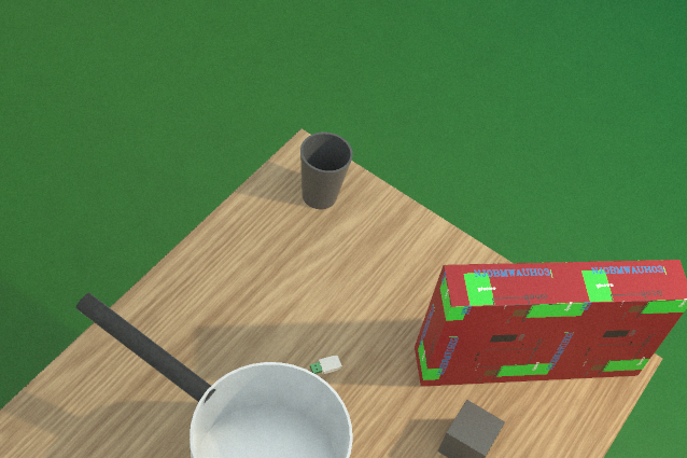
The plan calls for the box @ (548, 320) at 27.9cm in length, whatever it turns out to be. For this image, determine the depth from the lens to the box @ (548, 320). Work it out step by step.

Actual size ≈ 30.3 cm
Edges: (422, 326), (682, 313)
Apparent size = √((682 − 422)² + (326 − 313)²) = 260 px
Focal length ≈ 1050 px
Depth = focal length × actual size / apparent size = 1050 × 30.3 / 260 = 122.4 cm
